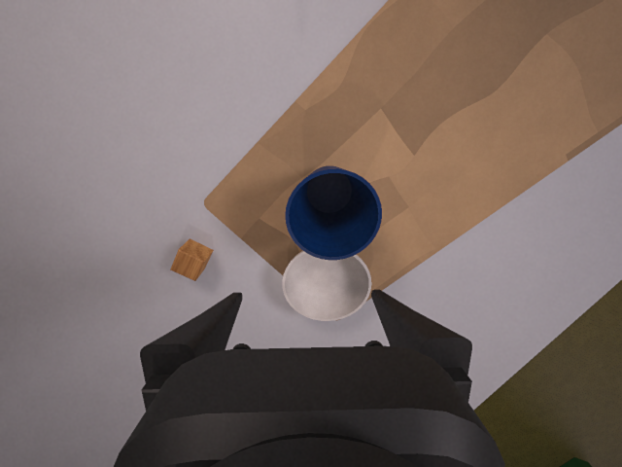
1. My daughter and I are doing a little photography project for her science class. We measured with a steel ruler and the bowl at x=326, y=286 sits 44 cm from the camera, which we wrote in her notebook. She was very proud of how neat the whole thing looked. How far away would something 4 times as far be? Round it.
176 cm.
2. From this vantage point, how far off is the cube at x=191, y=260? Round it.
About 39 cm.
